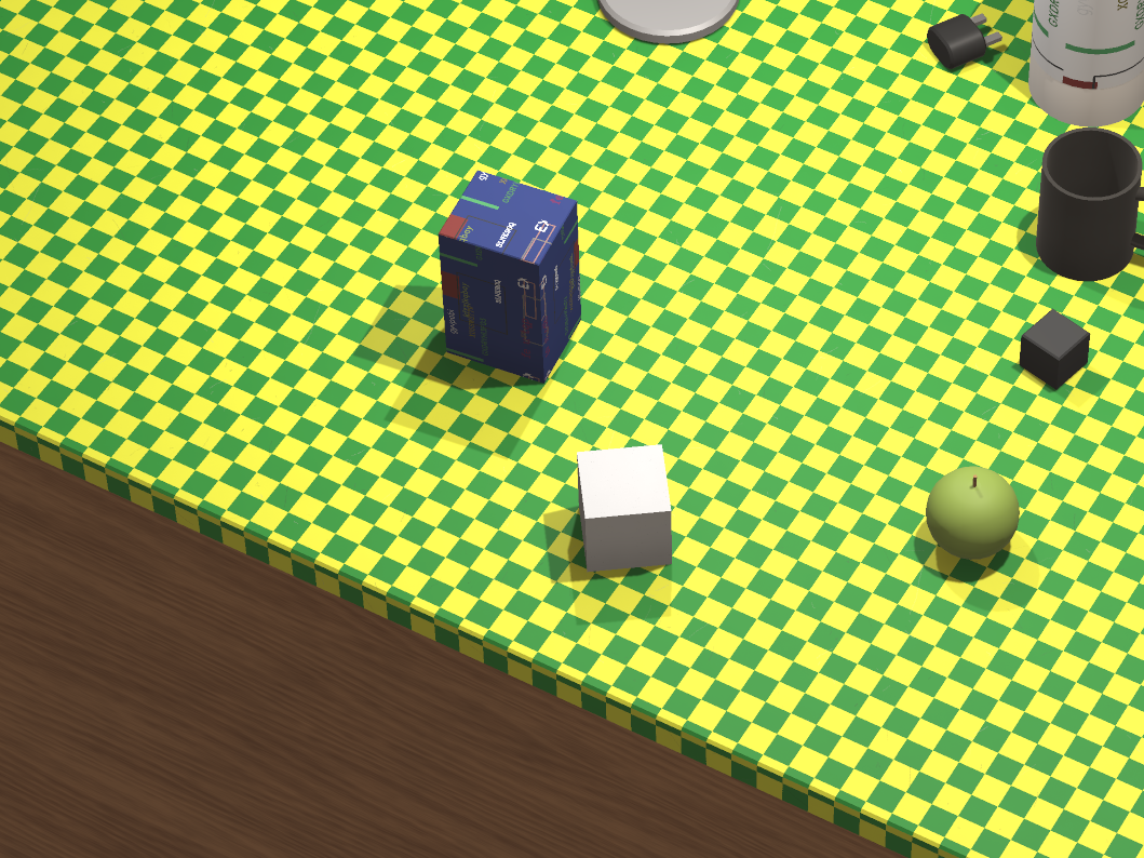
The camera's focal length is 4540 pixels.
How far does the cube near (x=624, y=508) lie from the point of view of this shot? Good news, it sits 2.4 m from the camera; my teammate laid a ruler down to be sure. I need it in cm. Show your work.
Depth = 240.0 cm (as stated)
So the depth is 240.0 cm.
